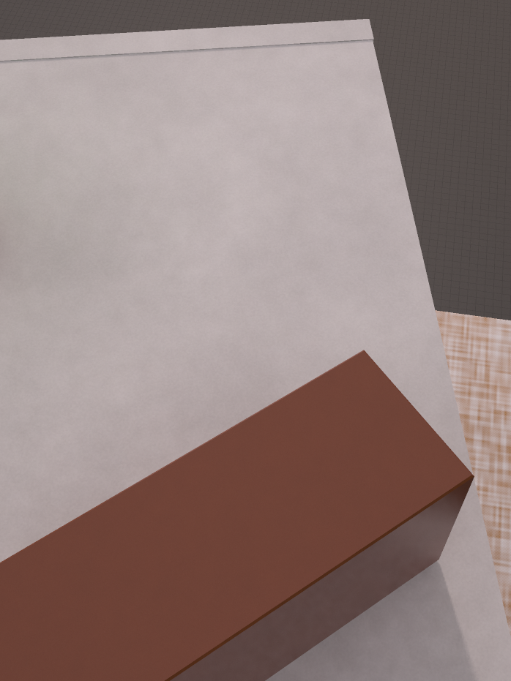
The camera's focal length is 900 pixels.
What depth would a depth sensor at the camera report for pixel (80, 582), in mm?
About 191 mm

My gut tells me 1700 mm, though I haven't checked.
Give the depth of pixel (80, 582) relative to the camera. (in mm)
About 191 mm

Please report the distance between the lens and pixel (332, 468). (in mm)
About 204 mm

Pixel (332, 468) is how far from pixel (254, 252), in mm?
About 122 mm

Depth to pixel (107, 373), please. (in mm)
About 283 mm

